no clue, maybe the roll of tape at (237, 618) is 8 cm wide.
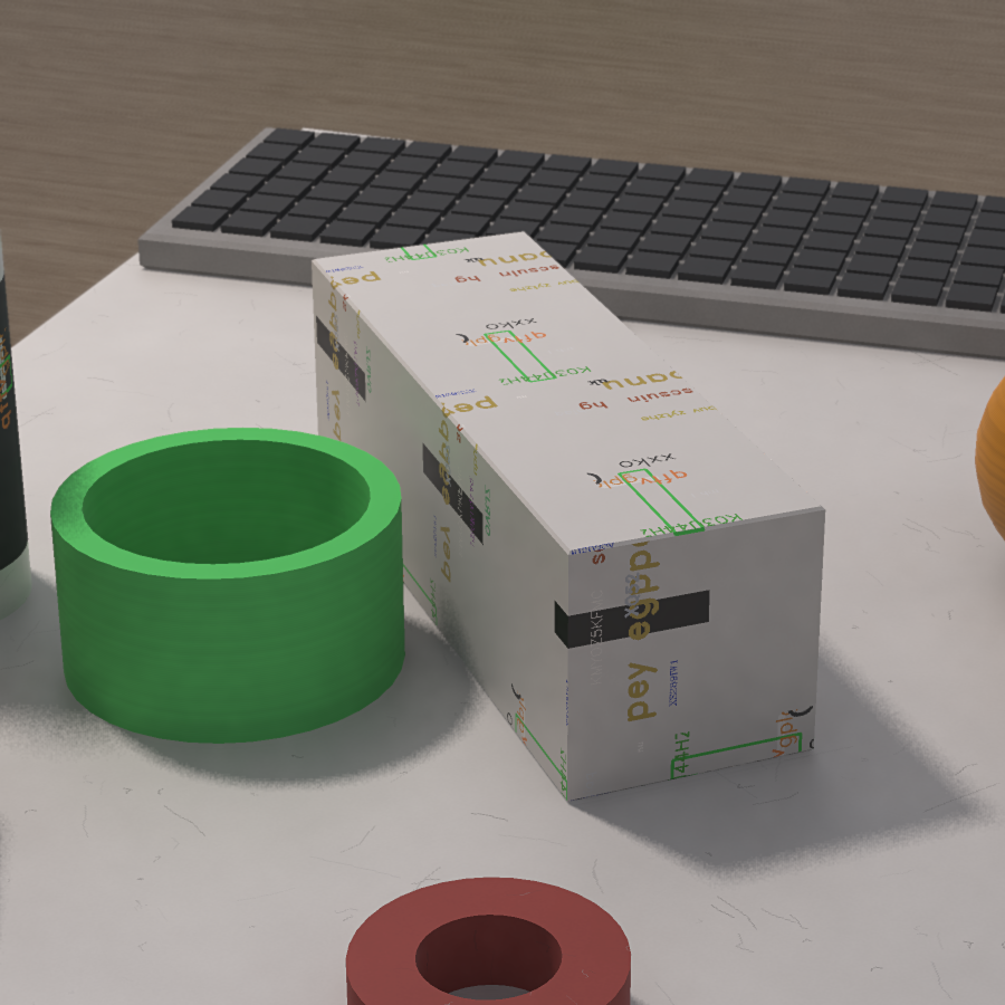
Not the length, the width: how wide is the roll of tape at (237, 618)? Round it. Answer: 9 cm
